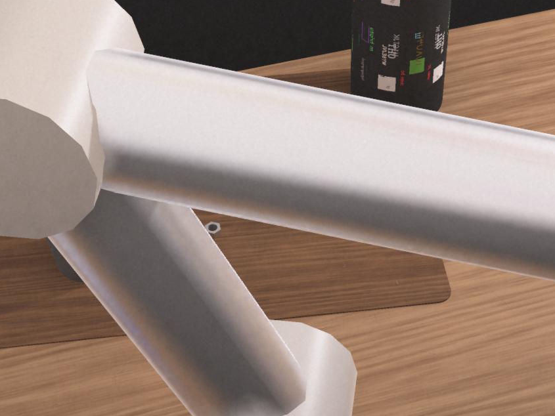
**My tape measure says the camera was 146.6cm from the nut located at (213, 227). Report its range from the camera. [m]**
1.466 meters

